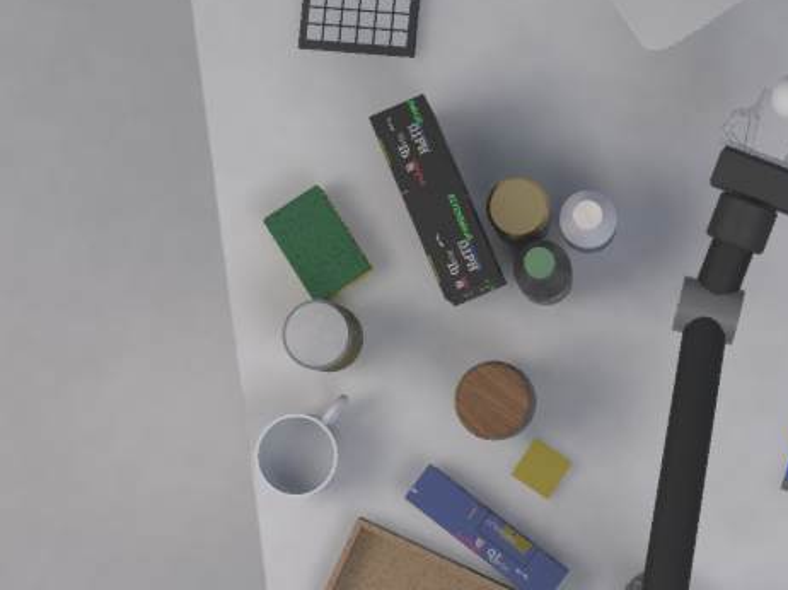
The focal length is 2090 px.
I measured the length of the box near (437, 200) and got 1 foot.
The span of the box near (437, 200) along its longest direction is 1 foot.
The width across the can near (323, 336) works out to 0.4 feet.
